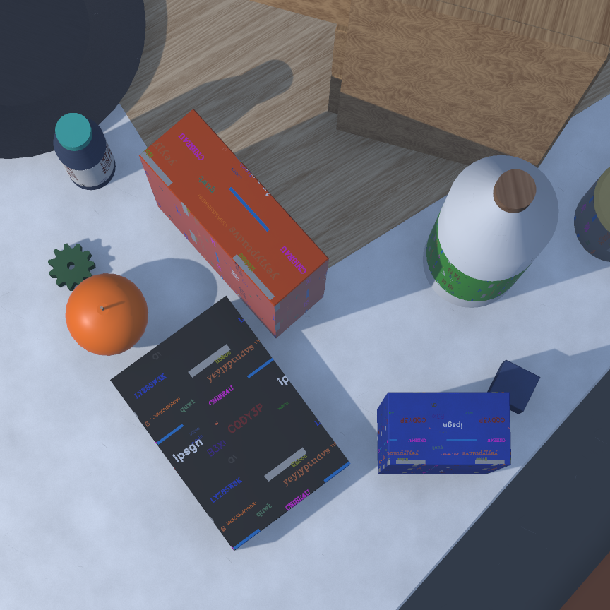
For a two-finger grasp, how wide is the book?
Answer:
0.13 metres
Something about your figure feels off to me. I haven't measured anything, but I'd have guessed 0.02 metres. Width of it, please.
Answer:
0.13 metres
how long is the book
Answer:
0.19 metres
